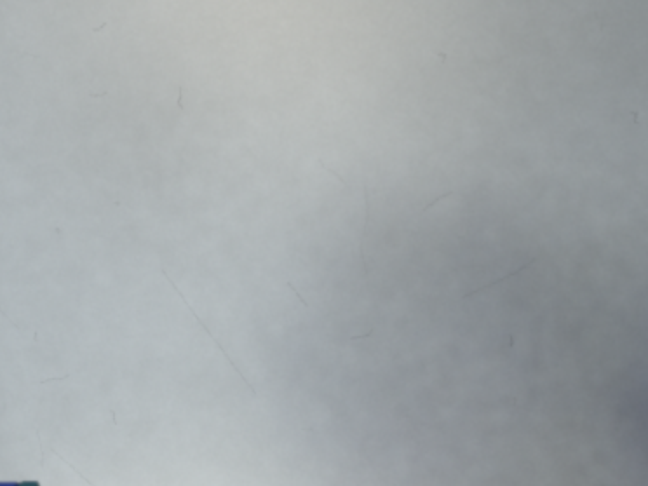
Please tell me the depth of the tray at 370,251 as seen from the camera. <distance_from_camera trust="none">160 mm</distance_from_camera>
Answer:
141 mm
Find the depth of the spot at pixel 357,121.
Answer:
138 mm
